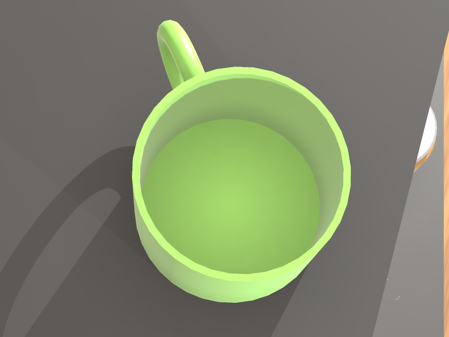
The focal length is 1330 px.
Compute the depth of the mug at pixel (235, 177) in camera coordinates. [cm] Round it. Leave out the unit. 63
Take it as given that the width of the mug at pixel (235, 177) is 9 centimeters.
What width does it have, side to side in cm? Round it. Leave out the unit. 9
